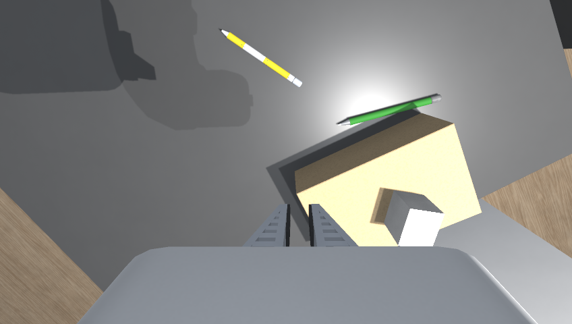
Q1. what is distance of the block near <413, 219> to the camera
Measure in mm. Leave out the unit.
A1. 281

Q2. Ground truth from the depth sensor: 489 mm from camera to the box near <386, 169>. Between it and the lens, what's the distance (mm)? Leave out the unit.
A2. 489

